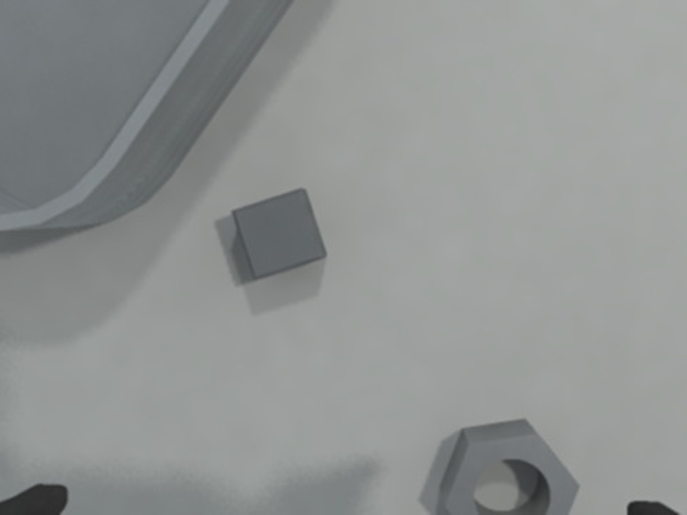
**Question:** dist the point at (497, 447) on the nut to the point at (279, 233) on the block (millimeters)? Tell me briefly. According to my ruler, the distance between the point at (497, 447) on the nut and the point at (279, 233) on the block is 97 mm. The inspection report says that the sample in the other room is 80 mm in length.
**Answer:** 97 mm

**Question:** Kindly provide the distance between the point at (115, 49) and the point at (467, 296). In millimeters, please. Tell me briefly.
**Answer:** 145 mm

